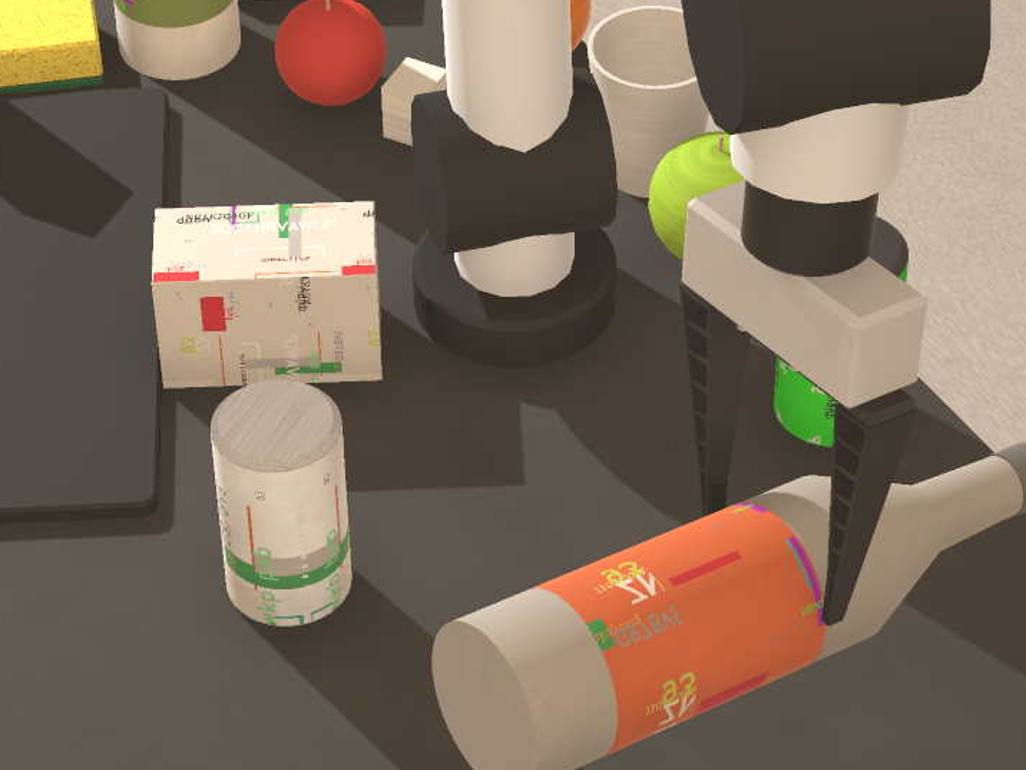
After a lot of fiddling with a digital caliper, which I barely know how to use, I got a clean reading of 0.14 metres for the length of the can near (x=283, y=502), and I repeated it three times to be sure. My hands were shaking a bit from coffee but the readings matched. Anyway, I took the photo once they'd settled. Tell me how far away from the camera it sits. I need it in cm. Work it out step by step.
Real size = 14.0 cm (given)
Opposite edges: (272, 380), (290, 626)
Size in pixels = sqrt((290 - 272)**2 + (626 - 380)**2) = 247 px
Focal length ~ 3370 px
Distance from the camera = focal length * real size / size in pixels = 3370 * 14.0 / 247 = 191.0 cm
